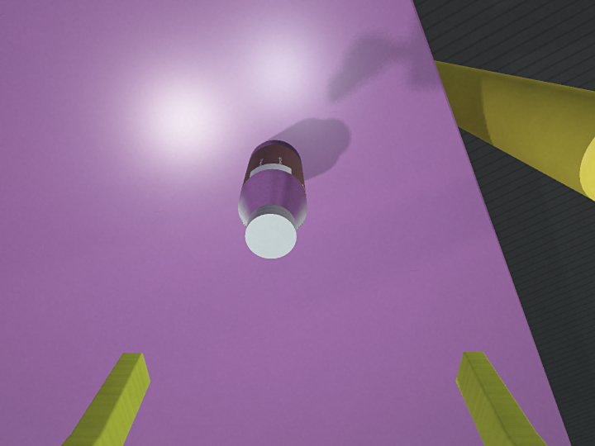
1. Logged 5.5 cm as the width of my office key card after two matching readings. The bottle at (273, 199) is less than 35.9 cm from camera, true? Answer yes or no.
Yes
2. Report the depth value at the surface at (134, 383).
The surface at (134, 383) is at a depth of 11.2 cm.
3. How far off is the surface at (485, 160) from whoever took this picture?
The depth of the surface at (485, 160) is 124 cm.
